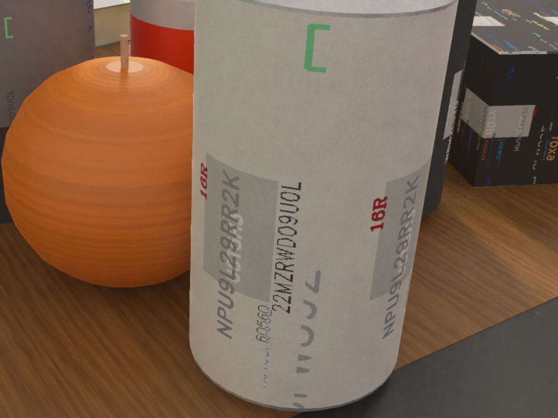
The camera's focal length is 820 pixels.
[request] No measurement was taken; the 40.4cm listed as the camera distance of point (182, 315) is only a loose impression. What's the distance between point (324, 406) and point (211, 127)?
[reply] Around 8.6cm
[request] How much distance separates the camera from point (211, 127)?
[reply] Around 20.6cm
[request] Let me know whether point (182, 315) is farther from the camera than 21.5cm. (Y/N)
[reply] Y
